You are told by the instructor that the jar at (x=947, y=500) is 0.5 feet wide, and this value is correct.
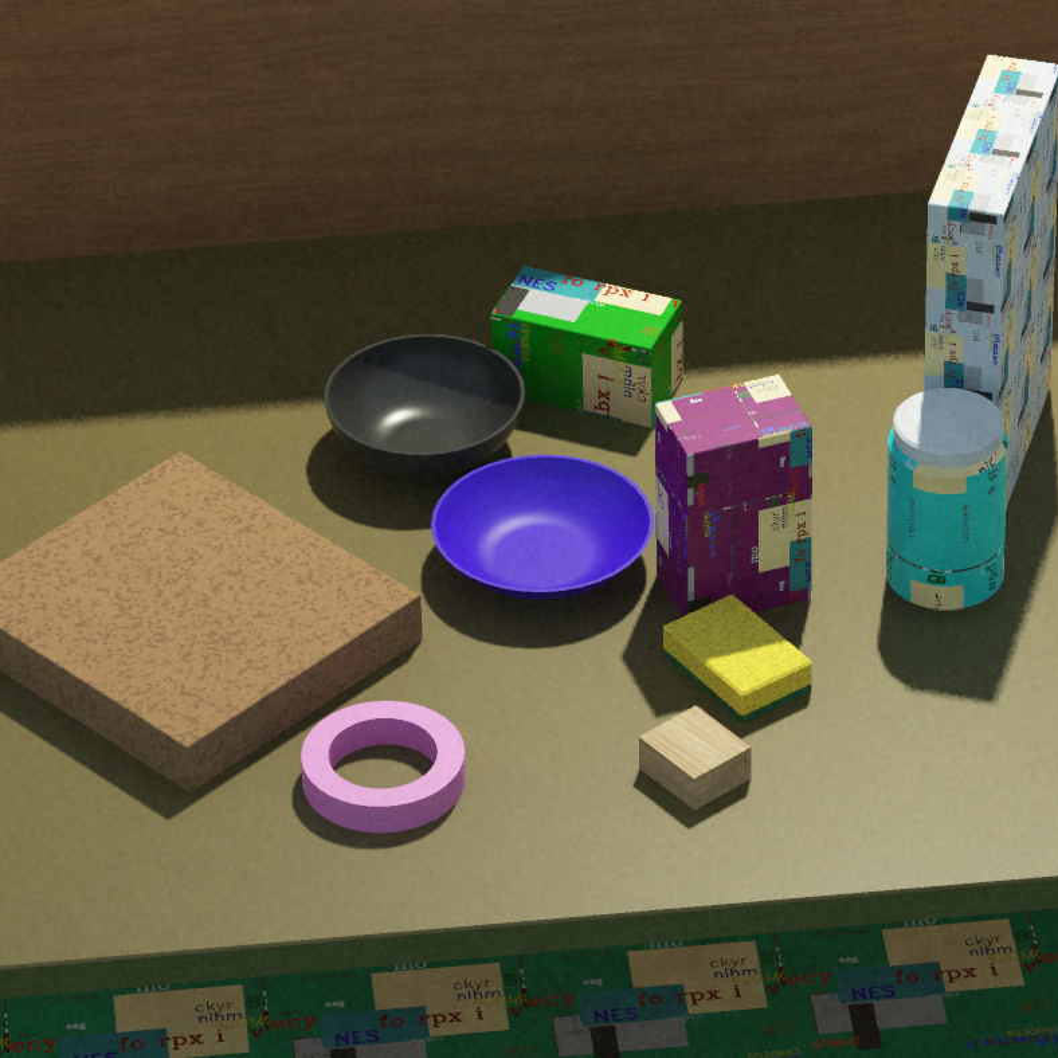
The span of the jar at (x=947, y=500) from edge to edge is 0.5 feet.
